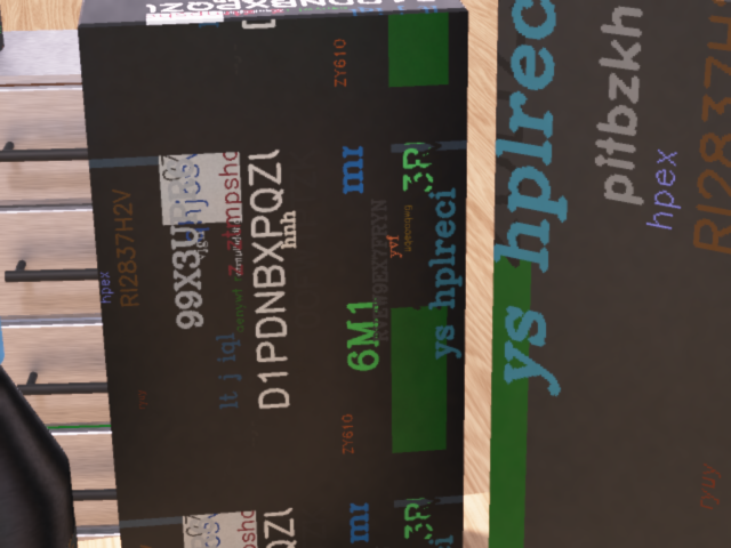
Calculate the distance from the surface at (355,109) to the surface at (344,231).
0.033 meters
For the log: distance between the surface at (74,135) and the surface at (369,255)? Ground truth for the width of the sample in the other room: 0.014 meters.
1.061 meters
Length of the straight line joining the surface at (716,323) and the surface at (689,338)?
0.007 meters
